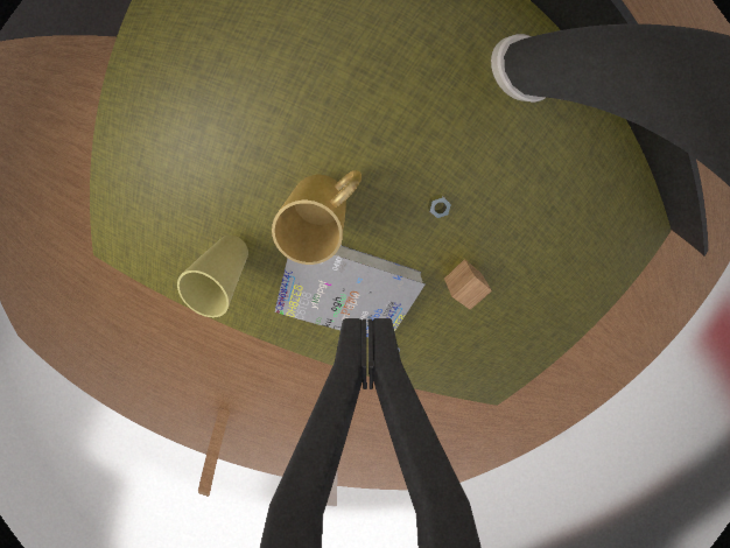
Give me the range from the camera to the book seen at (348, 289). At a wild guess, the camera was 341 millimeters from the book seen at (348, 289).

387 millimeters

